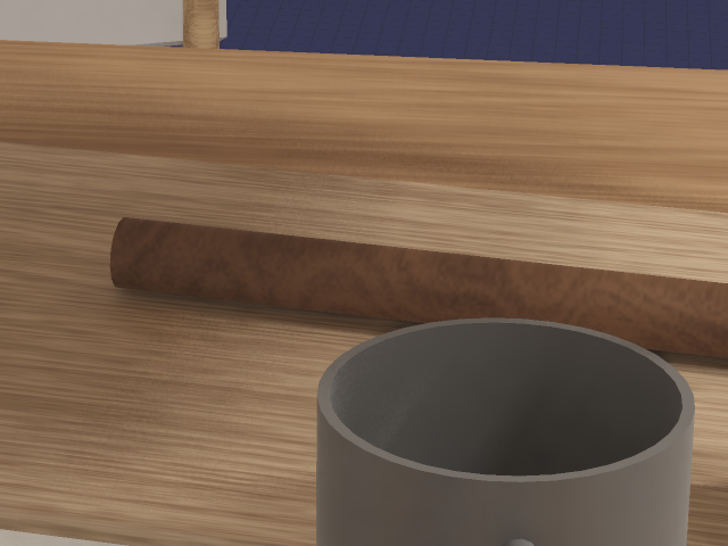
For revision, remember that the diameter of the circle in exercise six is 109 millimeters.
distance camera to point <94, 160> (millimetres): 1102
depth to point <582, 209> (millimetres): 1061
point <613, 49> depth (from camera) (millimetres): 3915
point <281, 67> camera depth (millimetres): 1229
